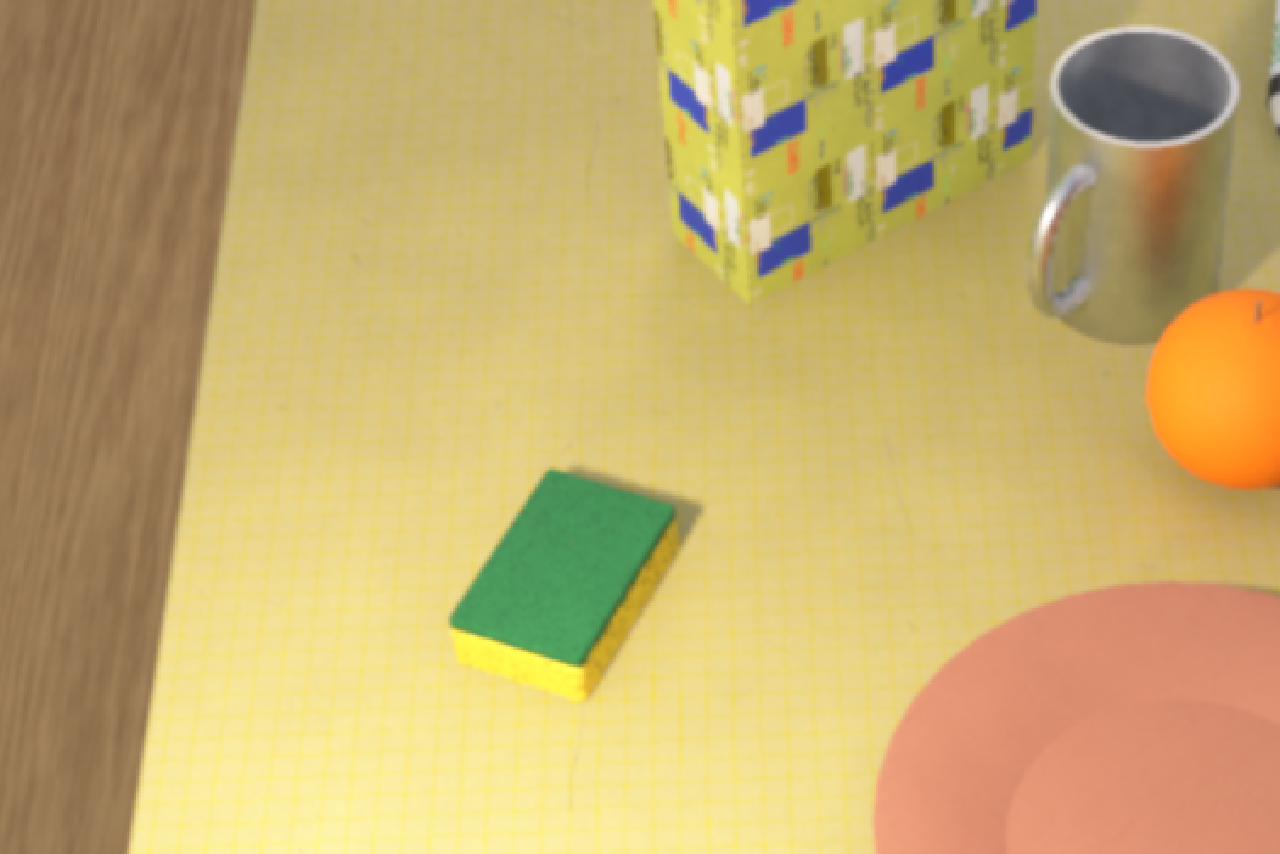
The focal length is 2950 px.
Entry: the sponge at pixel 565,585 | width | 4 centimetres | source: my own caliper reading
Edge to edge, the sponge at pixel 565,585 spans 4 centimetres.
